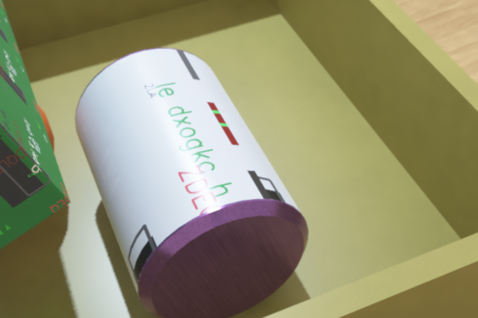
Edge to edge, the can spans 7 centimeters.
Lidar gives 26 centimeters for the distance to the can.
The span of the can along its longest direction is 13 centimeters.
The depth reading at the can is 26 centimeters.
